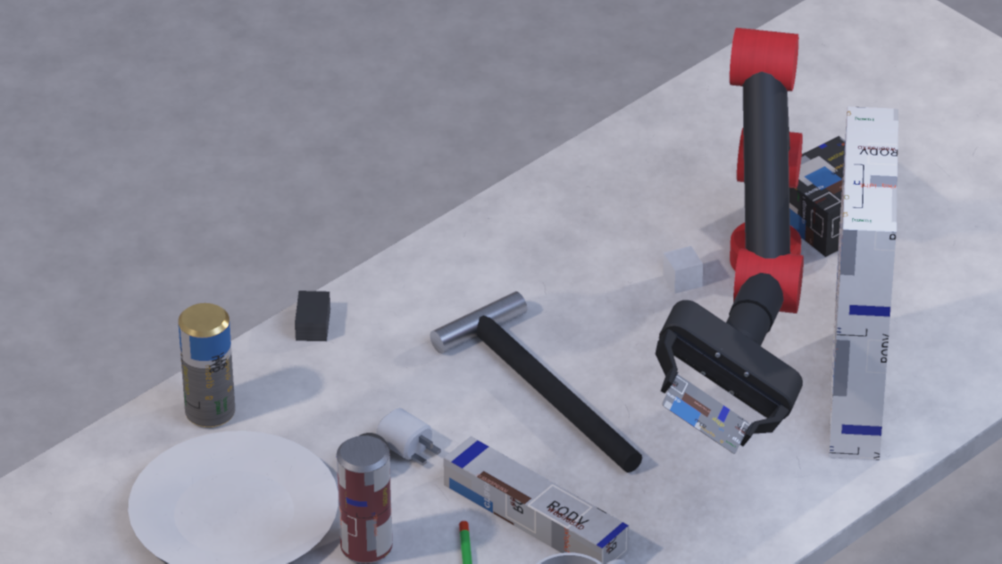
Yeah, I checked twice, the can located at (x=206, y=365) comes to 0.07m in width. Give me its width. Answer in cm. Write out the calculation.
Actual size = 7.0 cm (your figure)
There's nothing to calculate: the width is 7.0 cm.
